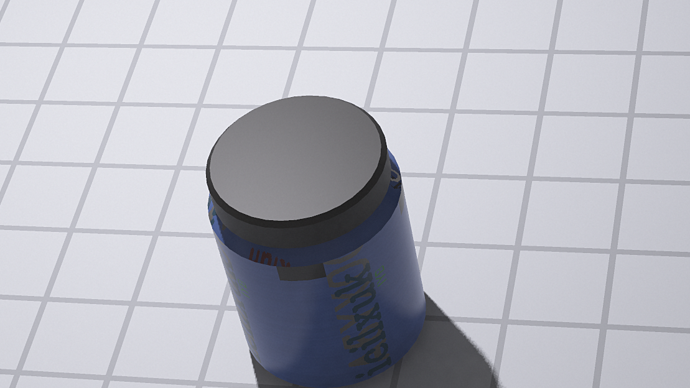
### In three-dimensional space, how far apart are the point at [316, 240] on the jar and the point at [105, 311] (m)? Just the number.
0.148

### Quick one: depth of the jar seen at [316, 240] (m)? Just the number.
0.715

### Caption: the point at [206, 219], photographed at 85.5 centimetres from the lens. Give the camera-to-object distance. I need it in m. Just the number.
0.855

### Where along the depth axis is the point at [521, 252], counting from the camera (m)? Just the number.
0.814

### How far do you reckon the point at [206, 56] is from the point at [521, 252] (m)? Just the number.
0.202

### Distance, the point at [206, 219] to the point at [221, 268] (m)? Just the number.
0.031

